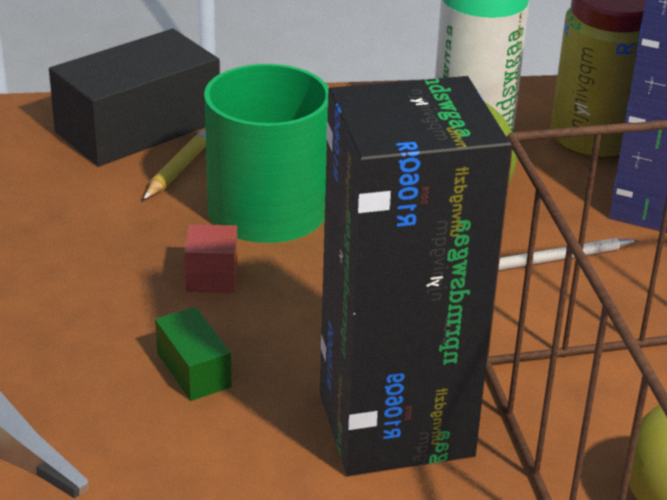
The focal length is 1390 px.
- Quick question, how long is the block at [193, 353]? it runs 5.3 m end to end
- 5.3 m can't be right. It looks like about 5.3 centimetres.
